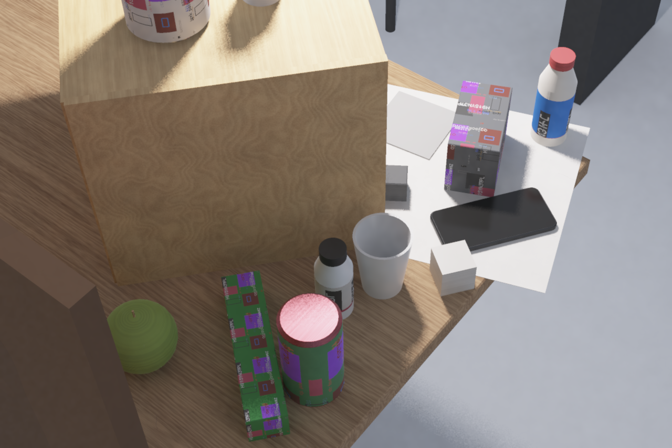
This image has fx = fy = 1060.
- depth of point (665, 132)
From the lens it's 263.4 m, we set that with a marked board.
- About 263.4 cm, going by the photo. Is 263.4 m a typo?
